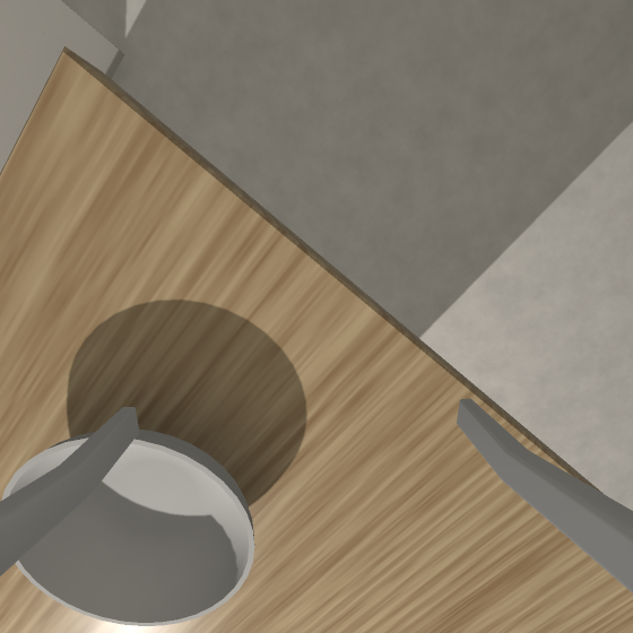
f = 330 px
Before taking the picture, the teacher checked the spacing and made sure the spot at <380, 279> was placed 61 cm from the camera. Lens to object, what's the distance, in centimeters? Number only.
61
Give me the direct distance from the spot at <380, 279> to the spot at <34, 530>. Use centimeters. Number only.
59
